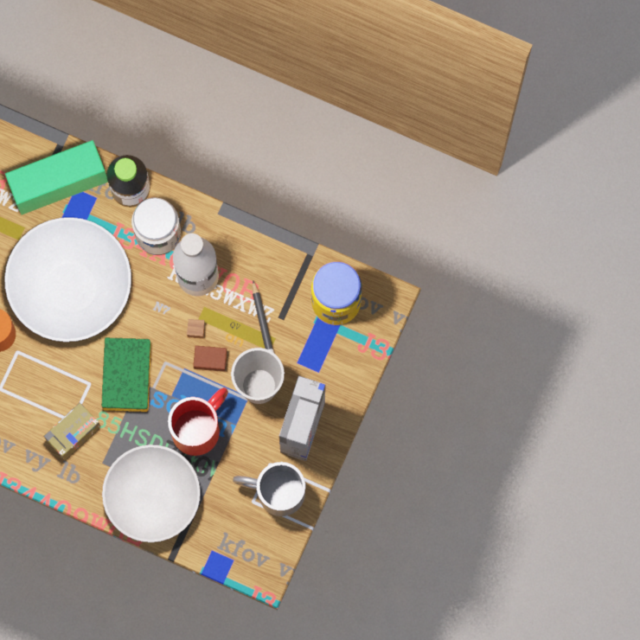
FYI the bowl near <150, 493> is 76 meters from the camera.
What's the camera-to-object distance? That 76 meters doesn't fit this picture. I'd estimate 4.61 meters.
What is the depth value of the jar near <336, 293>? about 4.54 meters
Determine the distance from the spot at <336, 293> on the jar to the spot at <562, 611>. about 0.91 meters
